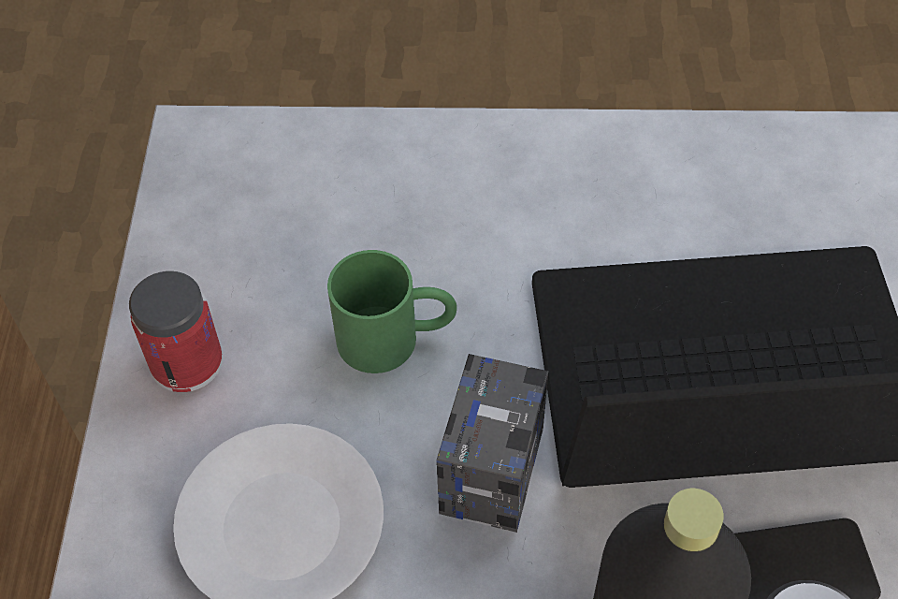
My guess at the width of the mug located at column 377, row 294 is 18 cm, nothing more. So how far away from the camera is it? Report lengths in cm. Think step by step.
Physical size ~ 8.6 cm
Edges: (336, 343), (411, 277)
Size in the image = sqrt((411 - 336)**2 + (343 - 277)**2) = 100 px
Focal length ~ 1260 px
Depth = focal length * physical size / size in the image = 1260 * 8.6 / 100 = 108.4 cm
